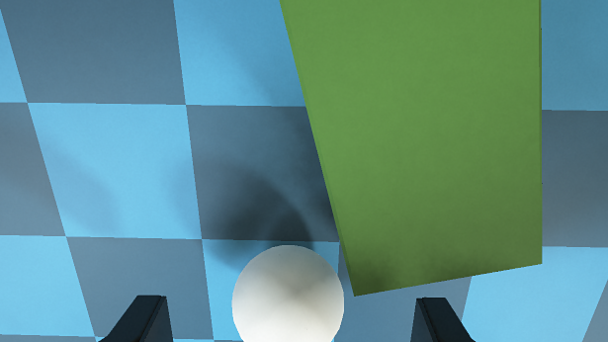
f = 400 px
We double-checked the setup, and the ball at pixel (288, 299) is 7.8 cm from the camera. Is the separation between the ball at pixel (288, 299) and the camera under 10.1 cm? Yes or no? Yes
